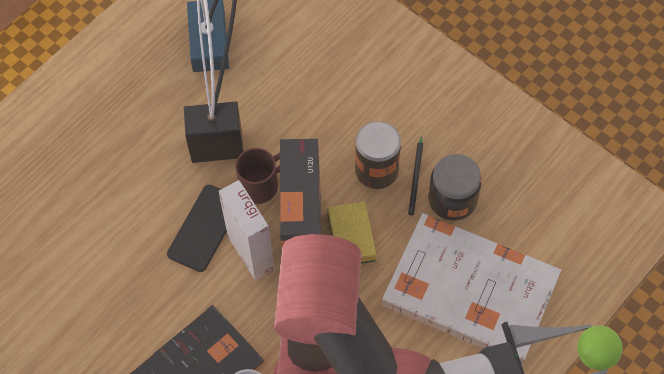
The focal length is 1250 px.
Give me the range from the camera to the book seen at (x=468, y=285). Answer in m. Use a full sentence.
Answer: In camera coordinates, the book seen at (x=468, y=285) has a depth of 2.01 m.
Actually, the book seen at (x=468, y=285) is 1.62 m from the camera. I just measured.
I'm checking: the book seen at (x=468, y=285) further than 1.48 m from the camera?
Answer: yep
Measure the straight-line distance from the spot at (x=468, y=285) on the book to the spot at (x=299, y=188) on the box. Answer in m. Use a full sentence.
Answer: A string stretched from the spot at (x=468, y=285) on the book to the spot at (x=299, y=188) on the box would measure 0.27 m.
